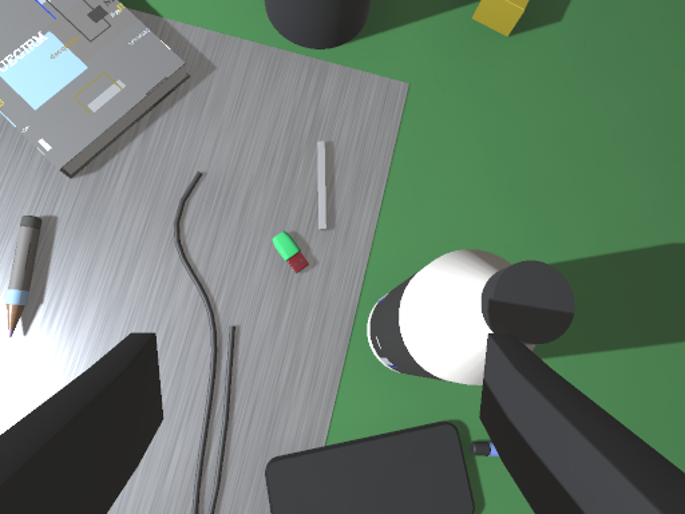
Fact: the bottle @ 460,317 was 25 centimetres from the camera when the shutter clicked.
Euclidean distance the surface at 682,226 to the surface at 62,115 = 60.7 centimetres.
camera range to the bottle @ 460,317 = 25 centimetres.
